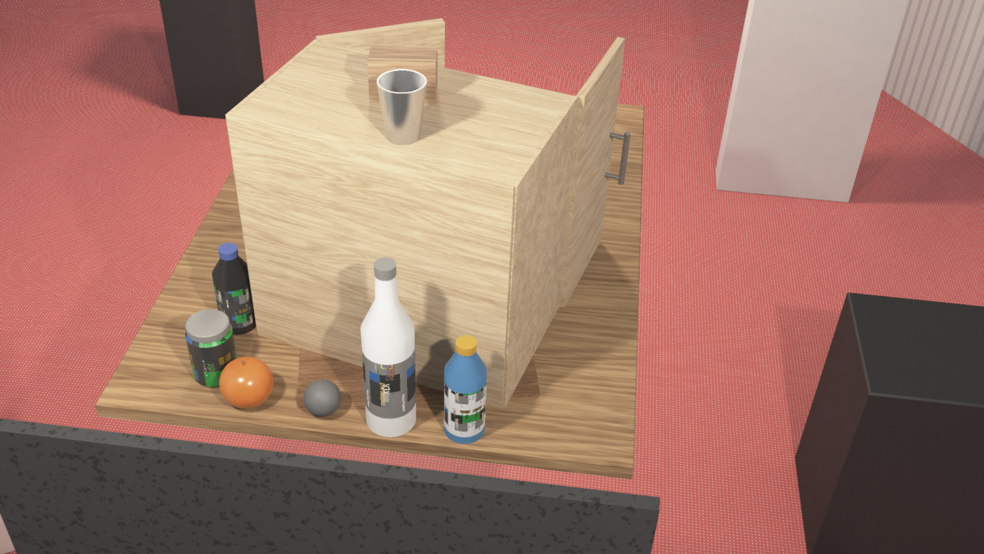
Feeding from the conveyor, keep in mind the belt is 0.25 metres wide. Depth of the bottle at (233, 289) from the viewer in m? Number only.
1.69

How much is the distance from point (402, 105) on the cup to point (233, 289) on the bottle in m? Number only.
0.48

